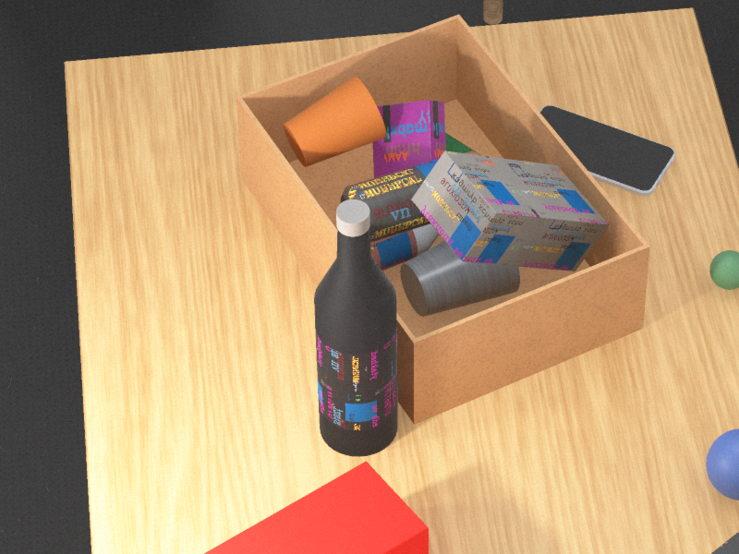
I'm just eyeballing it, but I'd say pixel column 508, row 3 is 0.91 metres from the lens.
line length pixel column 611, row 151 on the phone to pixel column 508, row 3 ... 1.19 metres
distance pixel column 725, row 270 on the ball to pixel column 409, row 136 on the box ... 0.35 metres
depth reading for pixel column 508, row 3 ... 4.15 metres
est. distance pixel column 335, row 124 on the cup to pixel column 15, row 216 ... 1.12 metres
